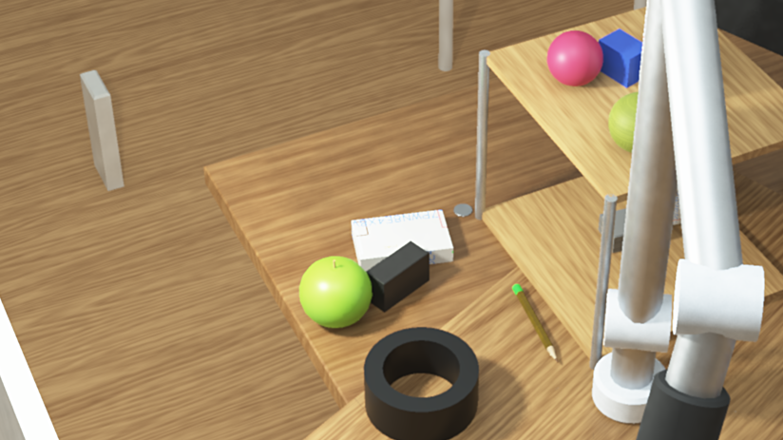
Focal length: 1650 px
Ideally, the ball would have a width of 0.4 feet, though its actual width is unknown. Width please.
Something like 0.2 feet.
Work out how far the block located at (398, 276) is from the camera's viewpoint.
About 5.7 feet.
